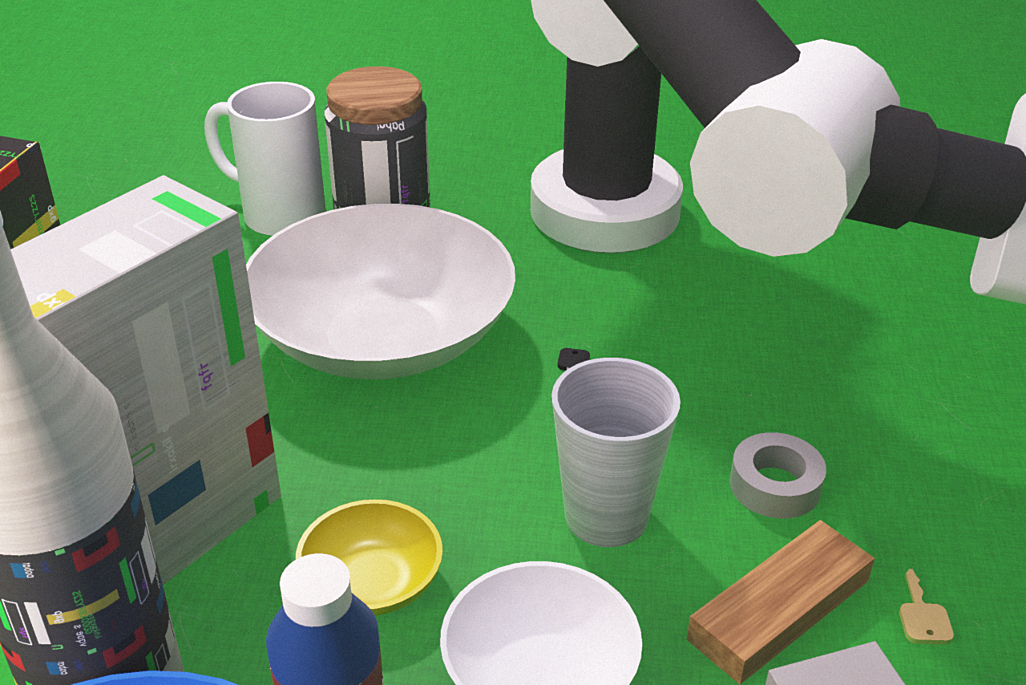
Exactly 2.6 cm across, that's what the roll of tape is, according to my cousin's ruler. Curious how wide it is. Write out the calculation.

Physical size = 2.6 cm (as stated)
Answer: 2.6 cm
